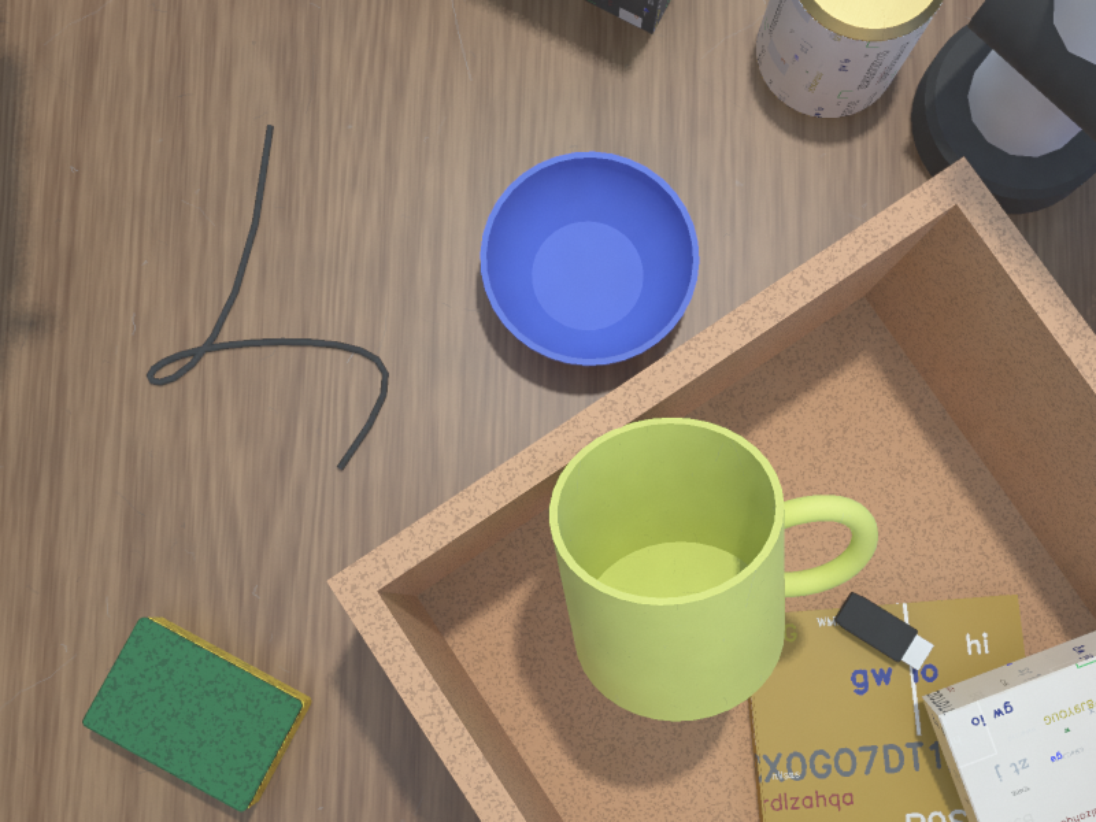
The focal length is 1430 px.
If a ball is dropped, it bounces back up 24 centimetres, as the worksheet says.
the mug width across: 11 centimetres
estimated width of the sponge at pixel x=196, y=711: 6 centimetres
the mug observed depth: 61 centimetres
